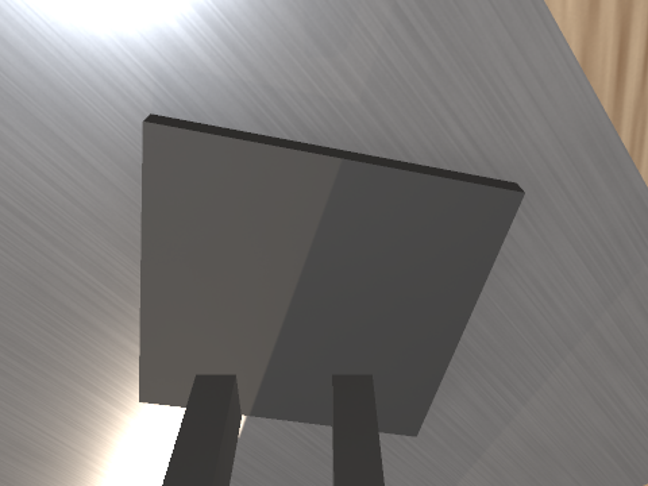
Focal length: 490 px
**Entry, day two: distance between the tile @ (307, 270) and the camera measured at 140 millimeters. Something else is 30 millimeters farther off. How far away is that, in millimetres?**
170 millimeters

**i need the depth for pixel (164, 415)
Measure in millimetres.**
~179 millimeters

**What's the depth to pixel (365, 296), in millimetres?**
~145 millimeters

